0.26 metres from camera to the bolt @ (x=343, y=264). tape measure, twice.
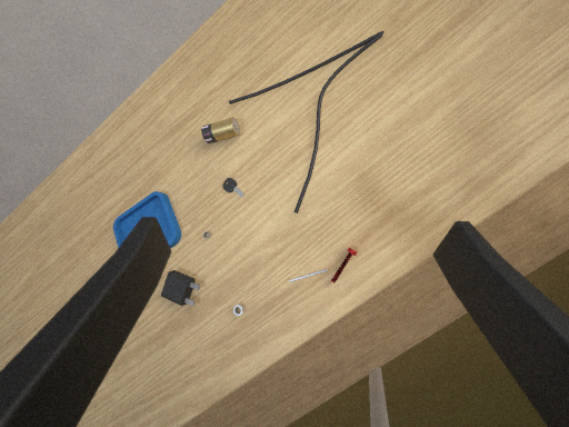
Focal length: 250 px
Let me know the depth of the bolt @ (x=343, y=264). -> Measured from the camera, the bolt @ (x=343, y=264) is 0.26 metres away.
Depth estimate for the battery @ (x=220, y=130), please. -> The camera is separated from the battery @ (x=220, y=130) by 0.319 metres.
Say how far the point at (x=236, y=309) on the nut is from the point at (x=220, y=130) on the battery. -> The point at (x=236, y=309) on the nut and the point at (x=220, y=130) on the battery are 0.221 metres apart.
